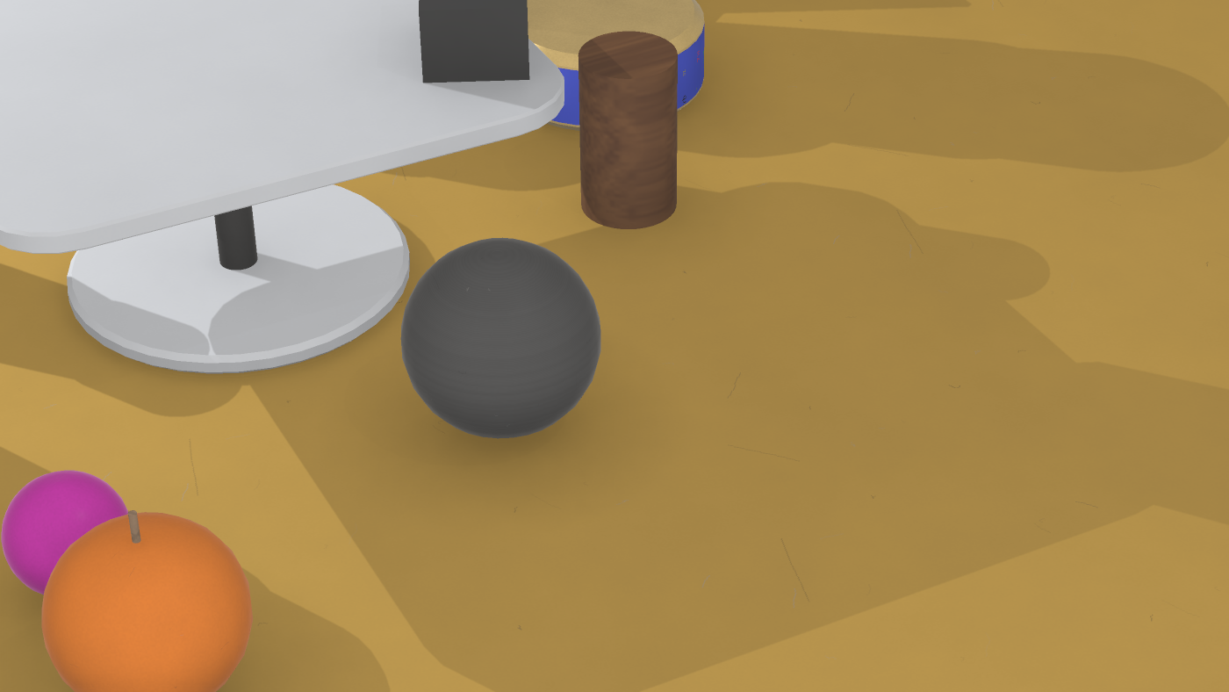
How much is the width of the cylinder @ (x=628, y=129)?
36 mm
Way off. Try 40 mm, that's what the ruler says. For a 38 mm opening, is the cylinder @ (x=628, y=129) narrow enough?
Nope
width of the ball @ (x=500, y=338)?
72 mm
